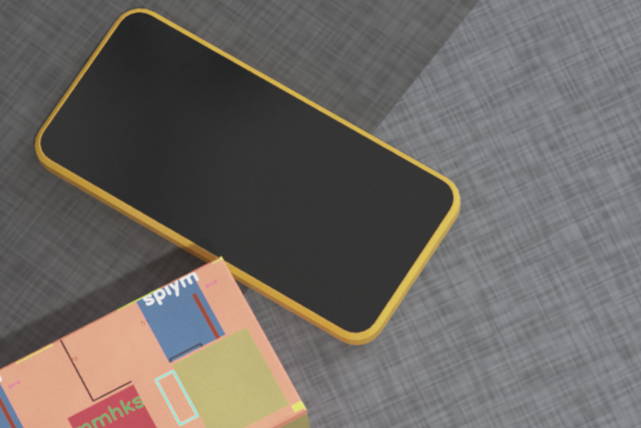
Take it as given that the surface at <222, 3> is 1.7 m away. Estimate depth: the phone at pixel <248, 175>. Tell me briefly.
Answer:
The distance from the camera to the phone at pixel <248, 175> is 1.67 m.
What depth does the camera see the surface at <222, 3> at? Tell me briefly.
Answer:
In camera coordinates, the surface at <222, 3> has a depth of 1.7 m.
